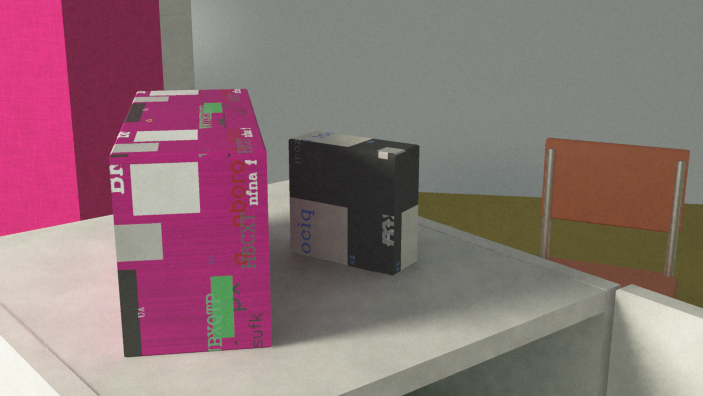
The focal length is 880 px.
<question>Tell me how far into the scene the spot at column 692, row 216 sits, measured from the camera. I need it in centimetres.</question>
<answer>481.3 centimeters</answer>
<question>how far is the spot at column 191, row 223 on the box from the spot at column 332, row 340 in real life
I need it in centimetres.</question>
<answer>8.9 centimeters</answer>
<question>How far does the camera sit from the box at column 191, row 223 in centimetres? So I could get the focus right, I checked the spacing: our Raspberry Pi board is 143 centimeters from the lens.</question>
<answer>38.6 centimeters</answer>
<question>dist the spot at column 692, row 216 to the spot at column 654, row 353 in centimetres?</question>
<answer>466.9 centimeters</answer>
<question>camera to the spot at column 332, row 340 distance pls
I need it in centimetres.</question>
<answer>41.7 centimeters</answer>
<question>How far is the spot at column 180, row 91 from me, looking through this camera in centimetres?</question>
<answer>53.3 centimeters</answer>
